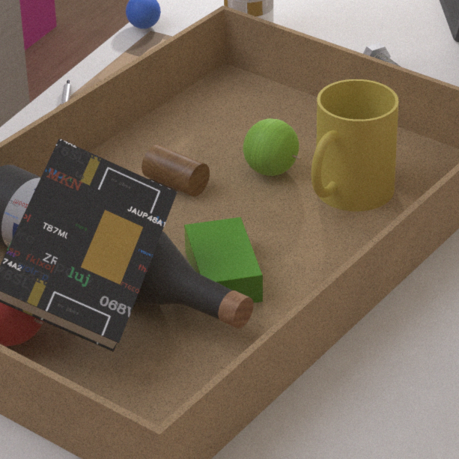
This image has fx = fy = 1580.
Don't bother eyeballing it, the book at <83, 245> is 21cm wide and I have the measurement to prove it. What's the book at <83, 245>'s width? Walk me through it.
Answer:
Real span = 21.0 cm (from the question)
Answer: 21.0 cm
